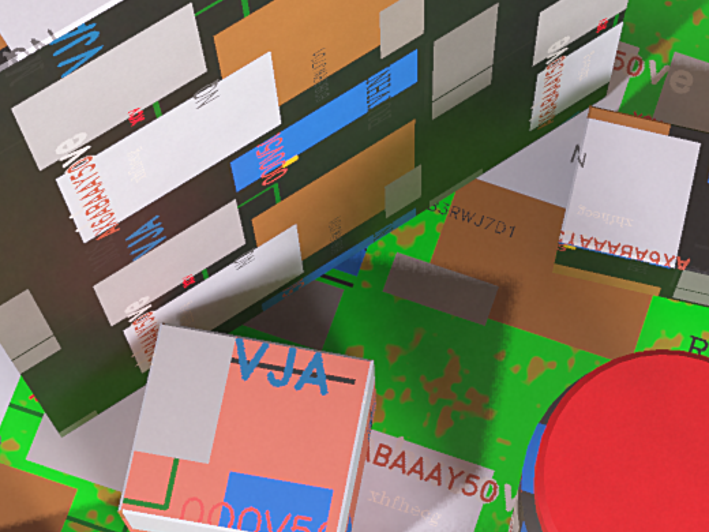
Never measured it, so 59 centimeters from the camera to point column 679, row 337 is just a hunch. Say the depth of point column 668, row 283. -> 79 centimeters
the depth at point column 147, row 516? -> 73 centimeters
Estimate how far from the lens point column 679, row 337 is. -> 80 centimeters
